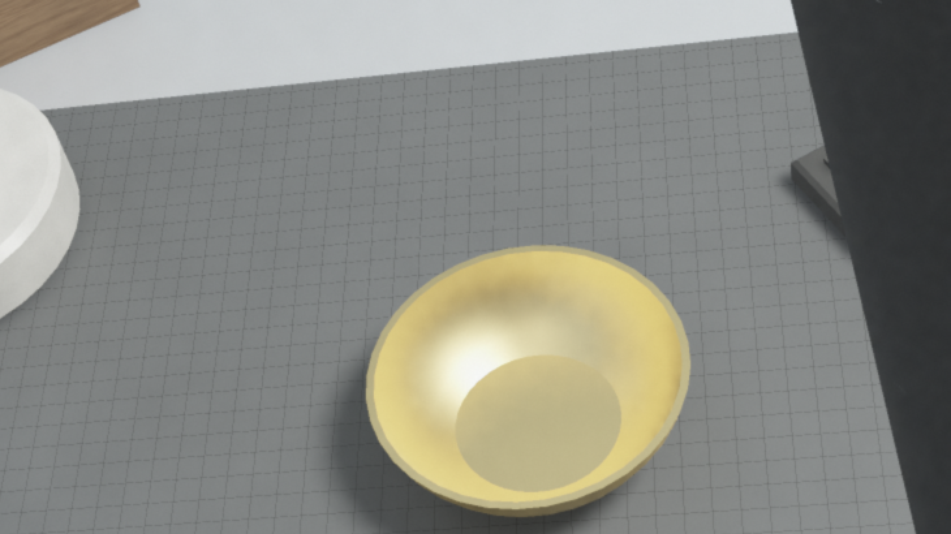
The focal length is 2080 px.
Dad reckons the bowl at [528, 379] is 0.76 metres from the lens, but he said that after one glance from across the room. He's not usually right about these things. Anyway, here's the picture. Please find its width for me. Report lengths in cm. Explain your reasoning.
Distance ≈ 76.1 cm
Opposite edges: (366, 380), (688, 380)
Size in the image = 688 - 366 = 322 px
Real size = distance · size in the image / focal length = 76.1 · 322 / 2080 = 11.8 cm
